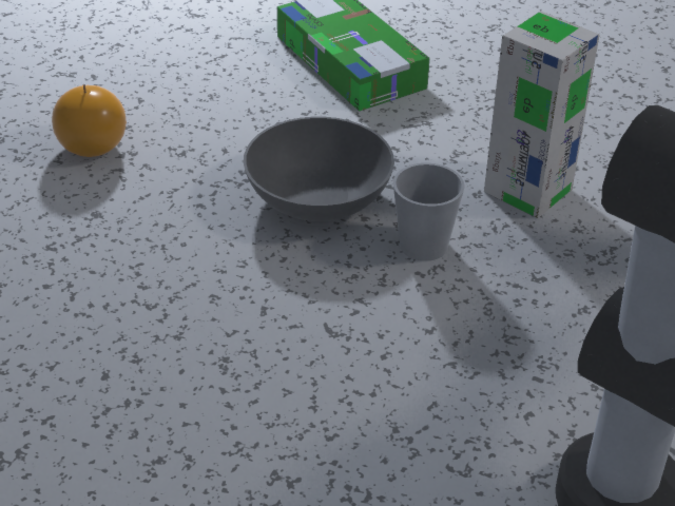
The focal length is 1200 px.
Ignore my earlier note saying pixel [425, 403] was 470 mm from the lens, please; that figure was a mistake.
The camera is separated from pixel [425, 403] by 1093 mm.
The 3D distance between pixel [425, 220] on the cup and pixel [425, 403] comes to 199 mm.
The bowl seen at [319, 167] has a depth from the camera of 1352 mm.
